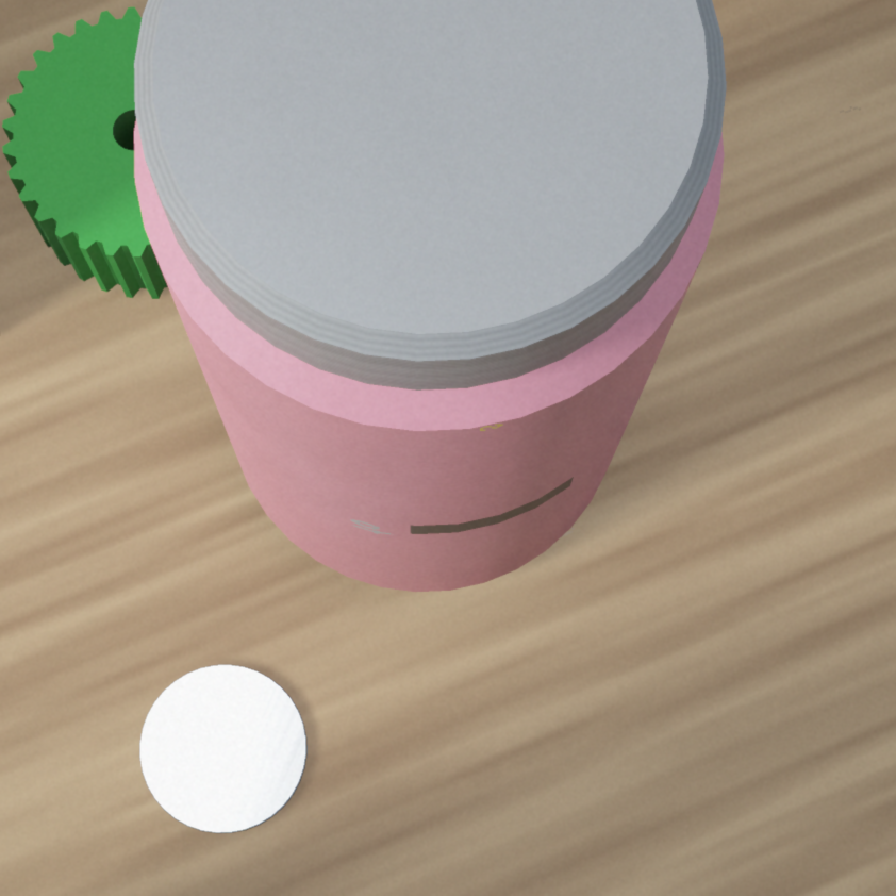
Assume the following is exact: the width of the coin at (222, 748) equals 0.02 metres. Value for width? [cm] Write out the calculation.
True span ~ 2.0 cm (given)
No estimate is needed, so the answer is 2.0 cm.
